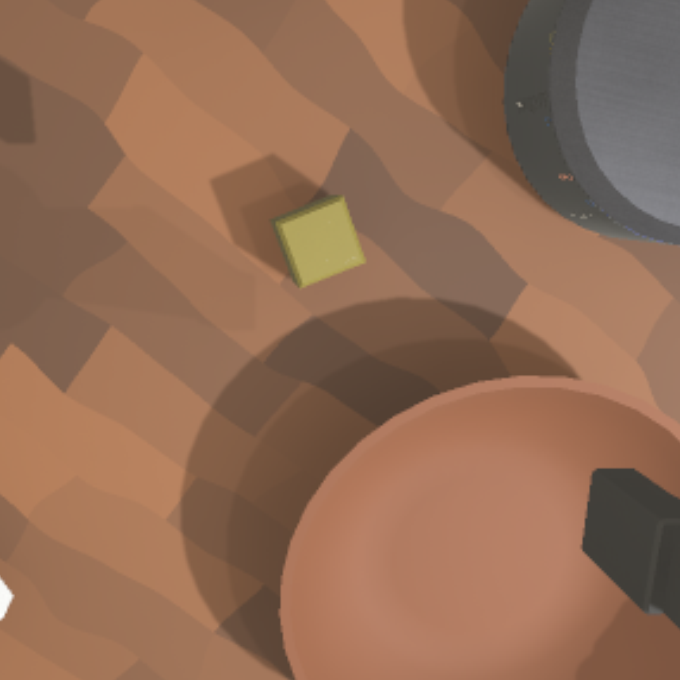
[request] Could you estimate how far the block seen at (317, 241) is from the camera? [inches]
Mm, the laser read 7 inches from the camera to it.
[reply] 7 inches
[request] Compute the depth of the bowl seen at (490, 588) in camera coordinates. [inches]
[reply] 9 inches
